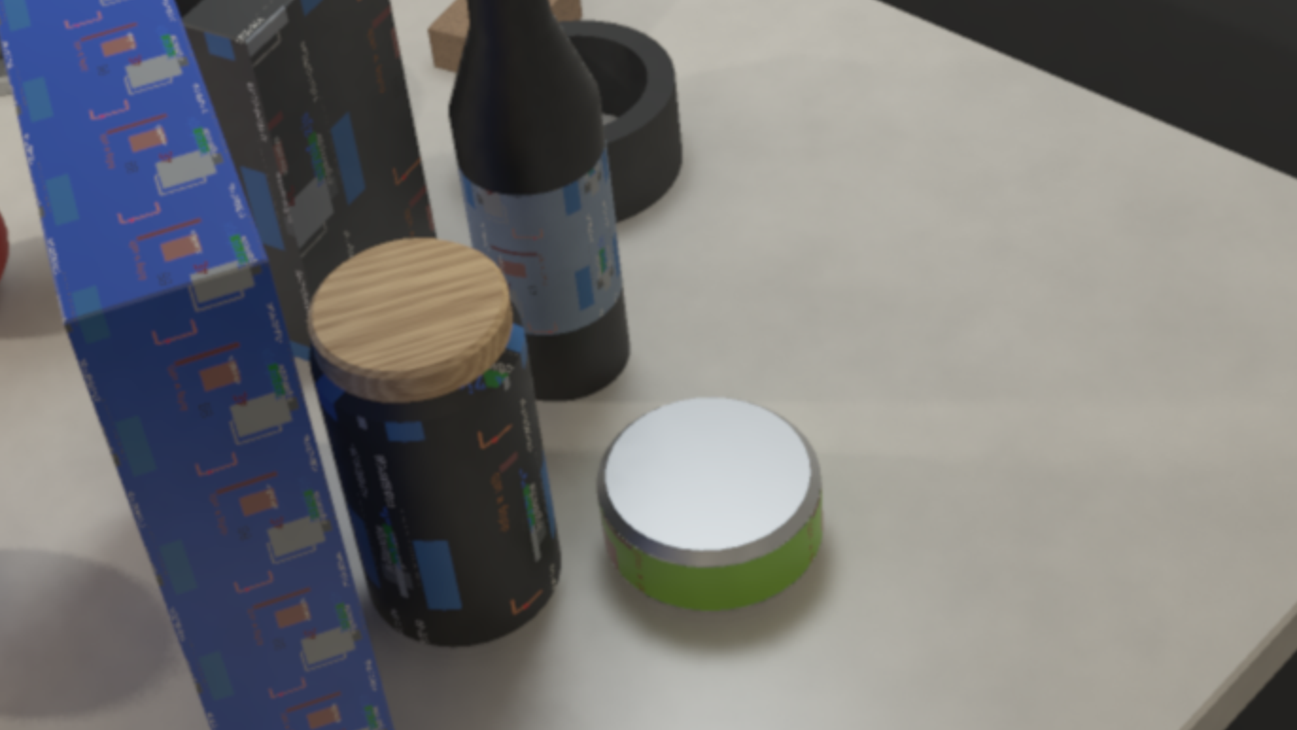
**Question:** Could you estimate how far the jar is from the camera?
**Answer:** 69.3 cm

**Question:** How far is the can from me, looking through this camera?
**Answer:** 76 cm

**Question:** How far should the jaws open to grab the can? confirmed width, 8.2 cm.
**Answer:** 8.2 cm

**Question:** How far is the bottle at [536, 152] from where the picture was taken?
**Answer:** 77.5 cm

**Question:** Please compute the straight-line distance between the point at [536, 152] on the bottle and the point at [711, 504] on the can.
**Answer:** 14.7 cm

